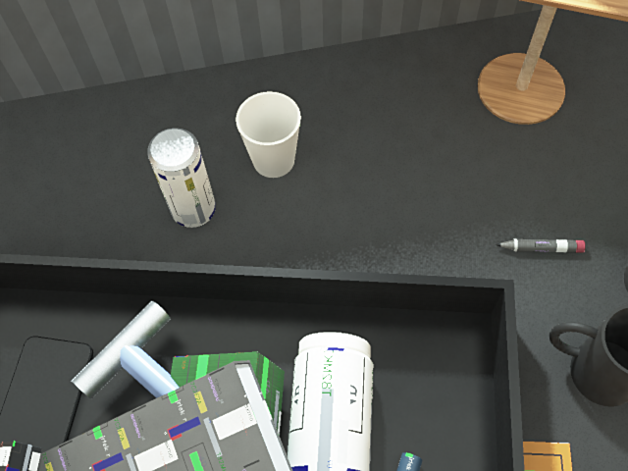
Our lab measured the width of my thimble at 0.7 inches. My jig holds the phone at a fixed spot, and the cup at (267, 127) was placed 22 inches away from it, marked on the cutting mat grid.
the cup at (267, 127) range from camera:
22 inches
